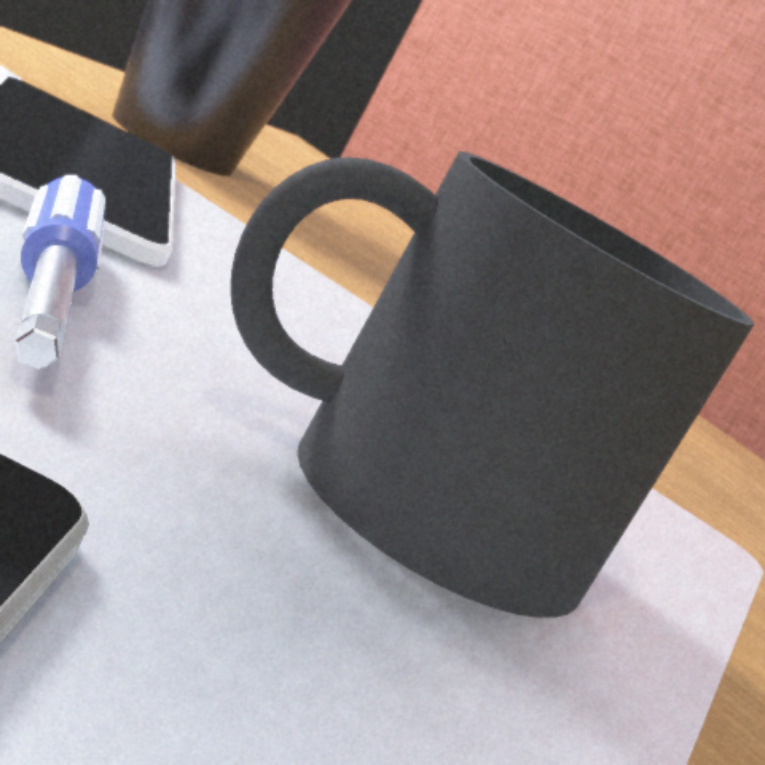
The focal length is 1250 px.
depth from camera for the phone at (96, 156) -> 44.4 centimetres.
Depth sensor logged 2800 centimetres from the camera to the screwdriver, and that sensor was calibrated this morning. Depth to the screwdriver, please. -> It looks closer to 30.3 centimetres, so I'd double-check that 2800 centimetres.
